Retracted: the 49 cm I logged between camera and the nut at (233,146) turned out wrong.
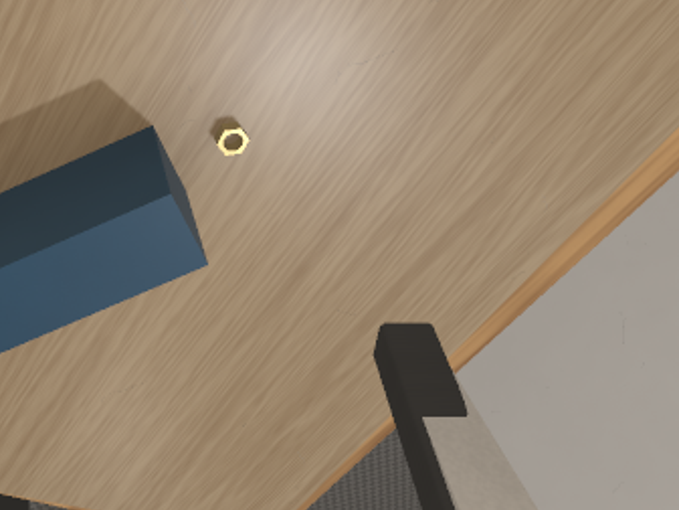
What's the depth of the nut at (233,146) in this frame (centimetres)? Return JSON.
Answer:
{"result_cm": 23.7}
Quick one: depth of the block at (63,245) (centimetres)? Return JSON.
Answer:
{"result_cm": 19.3}
